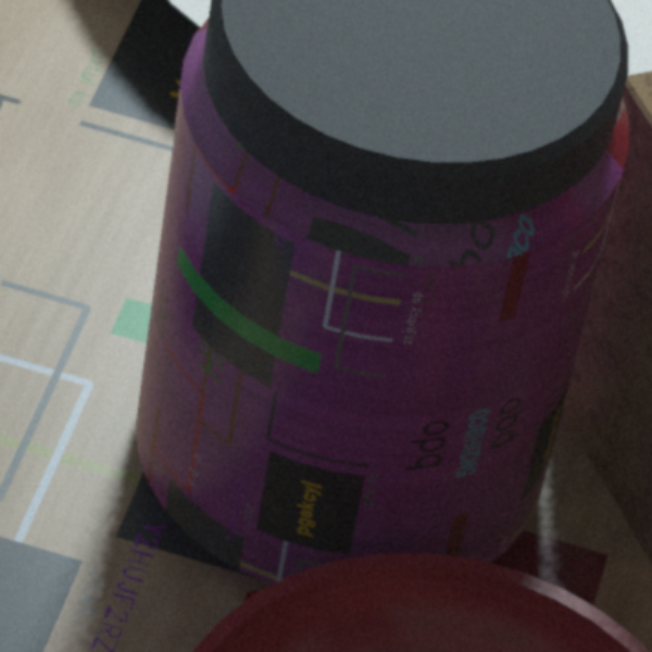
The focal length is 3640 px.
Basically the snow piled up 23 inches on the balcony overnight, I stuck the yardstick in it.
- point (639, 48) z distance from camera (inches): 32.1
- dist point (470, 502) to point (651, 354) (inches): 1.9
